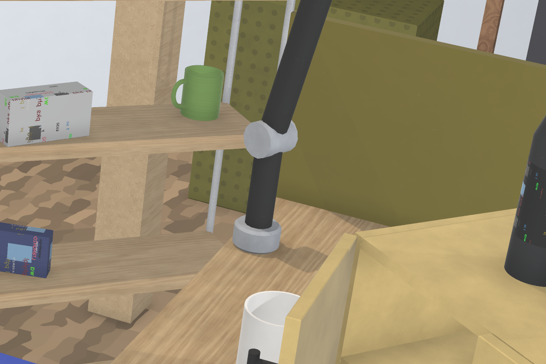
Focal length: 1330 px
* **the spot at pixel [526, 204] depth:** 1.2 m
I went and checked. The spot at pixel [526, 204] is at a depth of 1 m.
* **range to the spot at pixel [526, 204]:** 1 m
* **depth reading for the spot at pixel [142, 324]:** 2.6 m
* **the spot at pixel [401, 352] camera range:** 1.1 m
